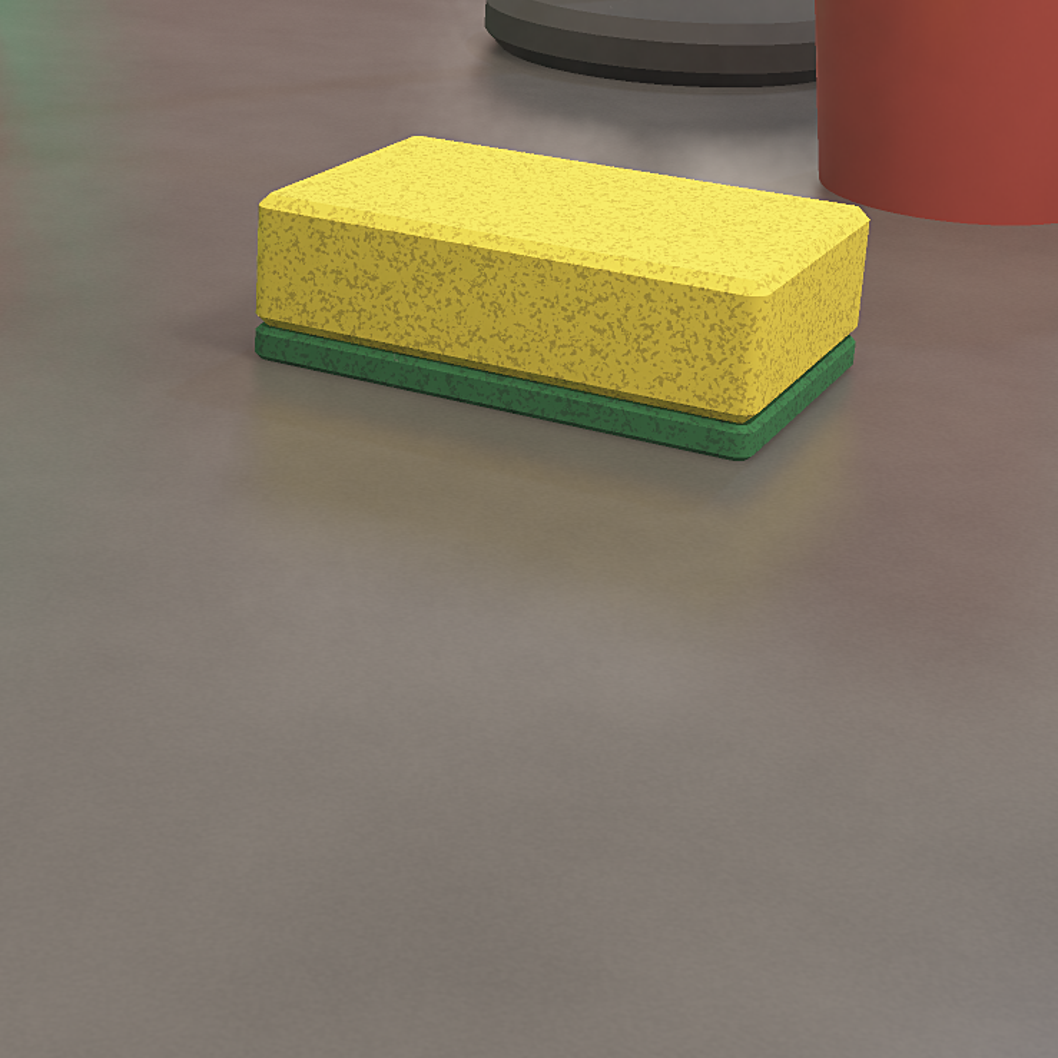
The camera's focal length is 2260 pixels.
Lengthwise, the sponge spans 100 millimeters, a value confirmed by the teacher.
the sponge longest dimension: 100 millimeters
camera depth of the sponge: 339 millimeters
